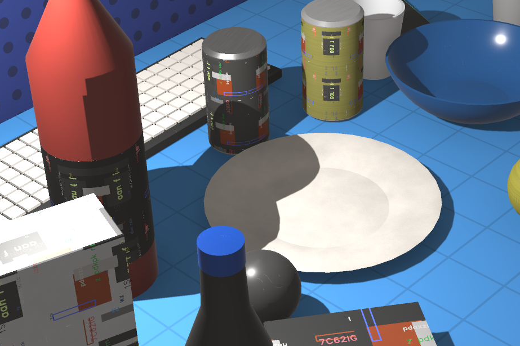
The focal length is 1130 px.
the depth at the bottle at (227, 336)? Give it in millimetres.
approx. 724 mm
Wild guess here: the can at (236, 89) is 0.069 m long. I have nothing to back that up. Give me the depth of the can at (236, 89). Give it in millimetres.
approx. 1144 mm
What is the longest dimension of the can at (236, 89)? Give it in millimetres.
approx. 129 mm
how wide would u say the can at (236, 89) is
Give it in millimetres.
approx. 64 mm
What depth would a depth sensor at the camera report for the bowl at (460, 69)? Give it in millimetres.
approx. 1287 mm
